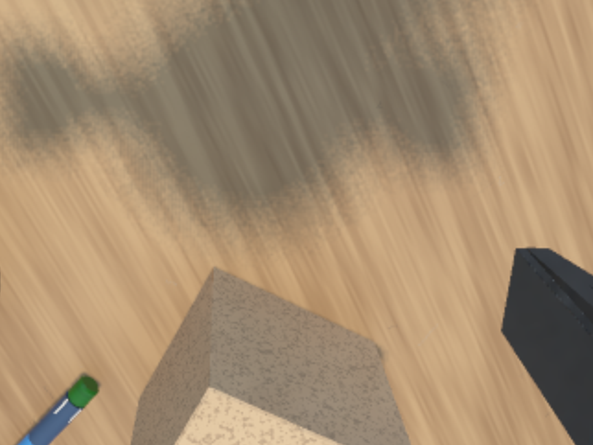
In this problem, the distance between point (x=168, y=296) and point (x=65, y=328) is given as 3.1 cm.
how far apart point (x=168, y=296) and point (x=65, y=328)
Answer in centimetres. 3.1 centimeters.
